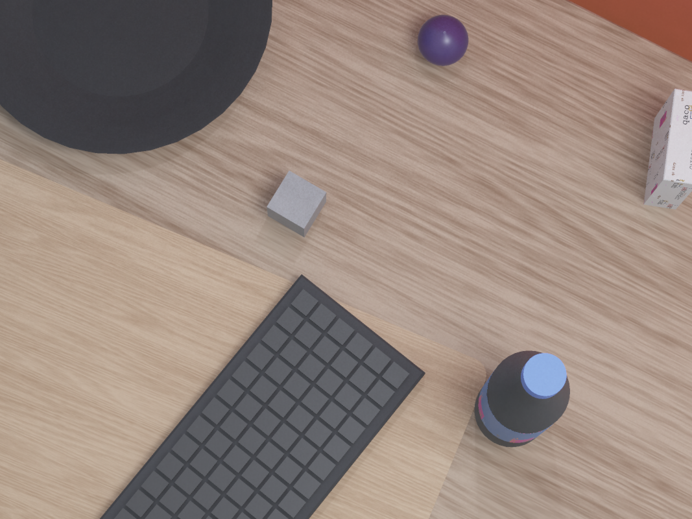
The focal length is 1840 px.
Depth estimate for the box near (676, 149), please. 4.8 ft.
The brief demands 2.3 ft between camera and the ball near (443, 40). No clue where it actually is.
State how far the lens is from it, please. 5 ft.
